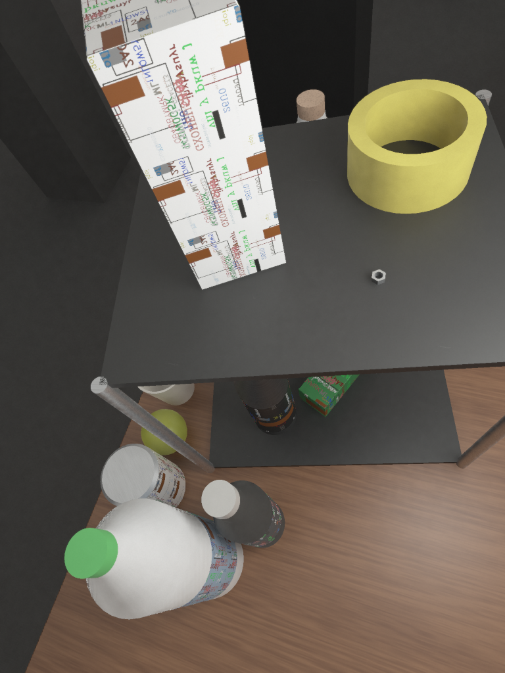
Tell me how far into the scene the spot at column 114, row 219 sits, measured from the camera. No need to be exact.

189 cm

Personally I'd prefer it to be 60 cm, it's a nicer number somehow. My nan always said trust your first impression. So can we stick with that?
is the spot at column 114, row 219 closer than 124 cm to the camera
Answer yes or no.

No

